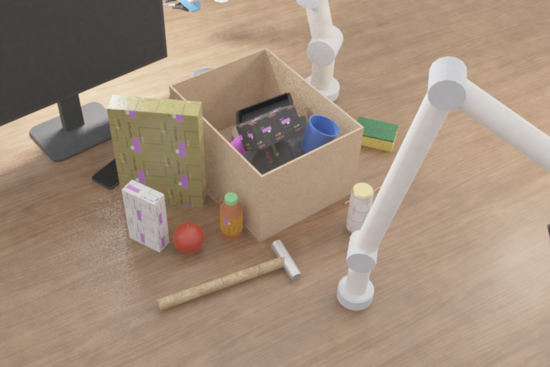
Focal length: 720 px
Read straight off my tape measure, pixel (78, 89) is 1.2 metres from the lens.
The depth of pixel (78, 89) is 1.2 metres.
